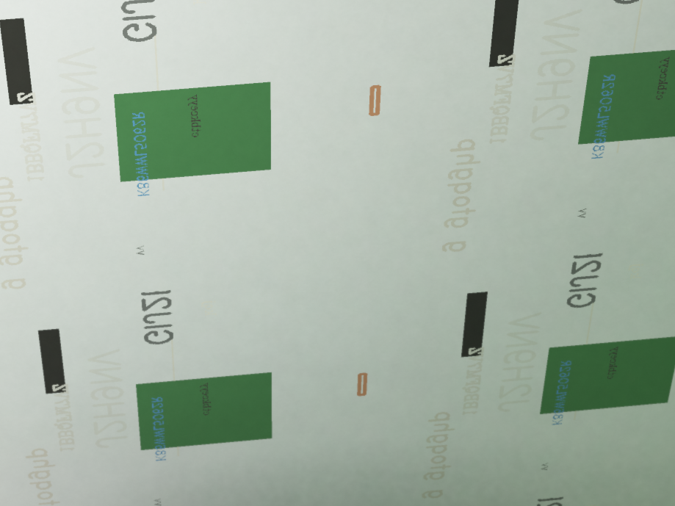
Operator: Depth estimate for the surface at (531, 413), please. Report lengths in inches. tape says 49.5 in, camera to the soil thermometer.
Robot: 18.6 in
